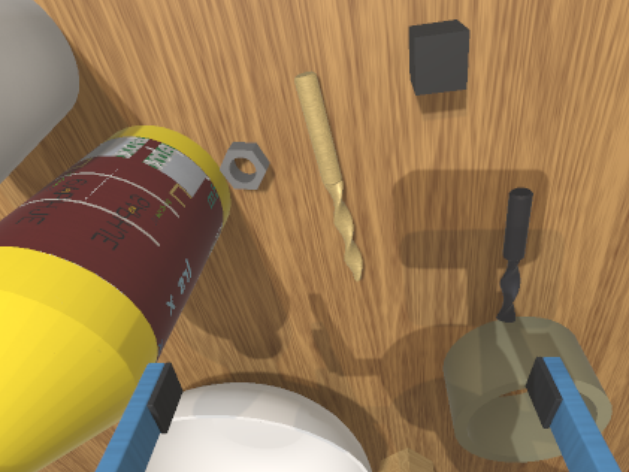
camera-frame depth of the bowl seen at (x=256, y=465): Approximately 35.8 cm.
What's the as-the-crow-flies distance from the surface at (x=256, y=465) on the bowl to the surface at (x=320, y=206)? Approximately 26.6 cm.
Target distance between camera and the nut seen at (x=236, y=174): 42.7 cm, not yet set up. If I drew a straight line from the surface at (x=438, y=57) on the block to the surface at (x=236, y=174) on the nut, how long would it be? Approximately 10.5 cm.
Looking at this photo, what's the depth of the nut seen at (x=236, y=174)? Approximately 21.1 cm.
